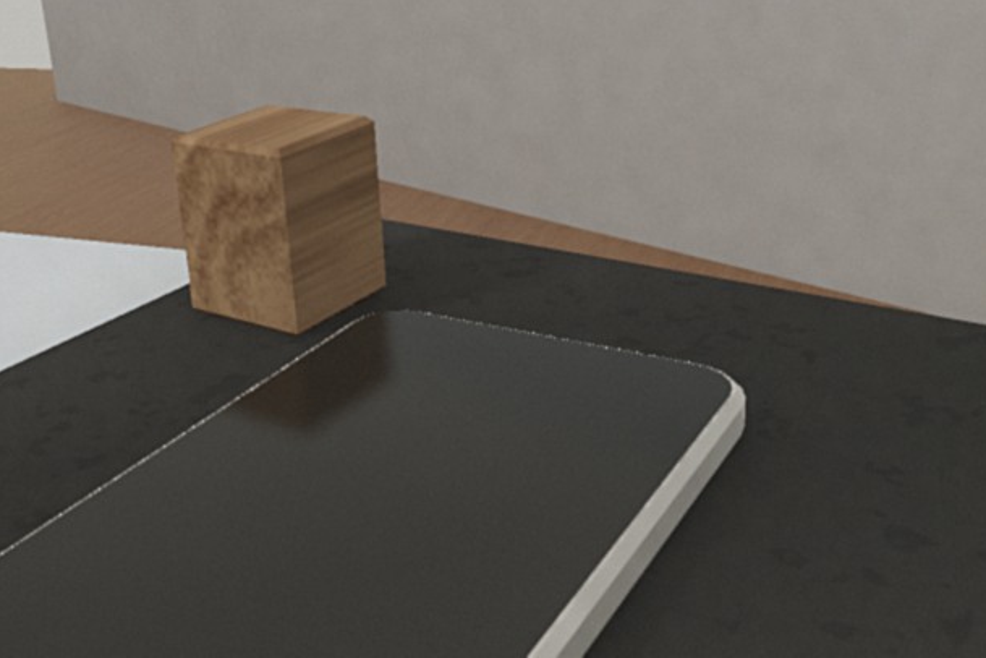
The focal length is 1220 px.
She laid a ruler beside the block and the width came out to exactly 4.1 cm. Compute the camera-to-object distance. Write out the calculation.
Actual size ≈ 4.1 cm (as stated)
Opposite edges: (184, 227), (379, 214)
Size in the image = √((379 − 184)² + (227 − 214)²) = 195 px
Distance = focal length × actual size / size in the image = 1220 × 4.1 / 195 = 25.7 cm
